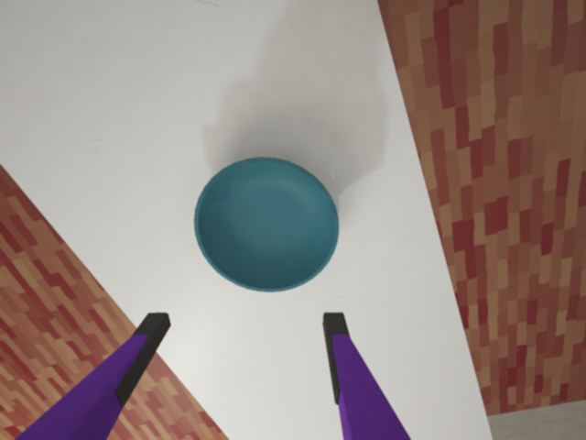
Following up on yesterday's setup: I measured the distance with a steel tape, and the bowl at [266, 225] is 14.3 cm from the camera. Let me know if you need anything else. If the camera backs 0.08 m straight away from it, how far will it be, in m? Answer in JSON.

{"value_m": 0.223}

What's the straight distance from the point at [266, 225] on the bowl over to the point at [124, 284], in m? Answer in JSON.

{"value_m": 0.107}

